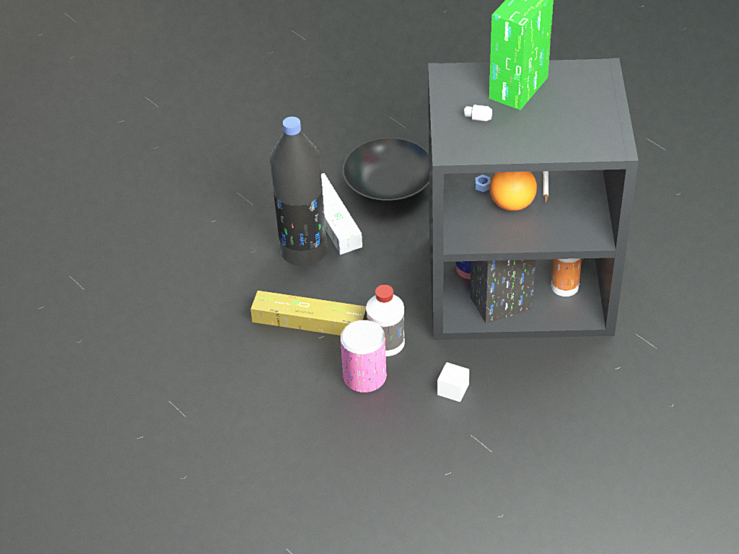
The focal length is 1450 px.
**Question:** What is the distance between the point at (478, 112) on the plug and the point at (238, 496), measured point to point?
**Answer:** 2.4 feet

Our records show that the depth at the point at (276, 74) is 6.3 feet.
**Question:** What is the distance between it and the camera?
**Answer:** 6.3 feet

